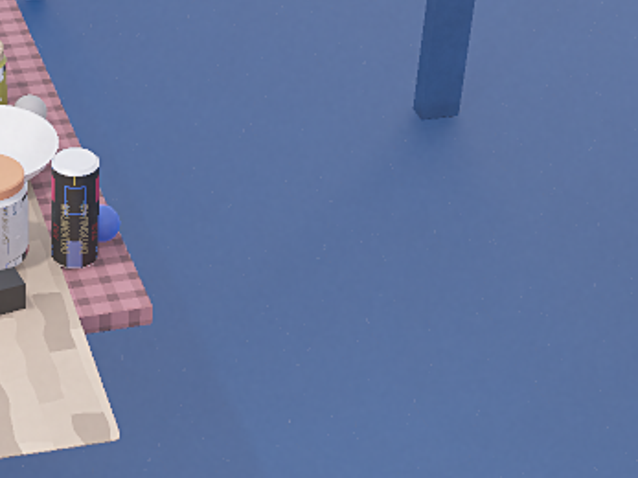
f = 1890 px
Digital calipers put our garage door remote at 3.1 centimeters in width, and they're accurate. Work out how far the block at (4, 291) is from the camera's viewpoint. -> It's about 203 centimeters away.
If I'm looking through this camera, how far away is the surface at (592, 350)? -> About 310 centimeters from the camera.
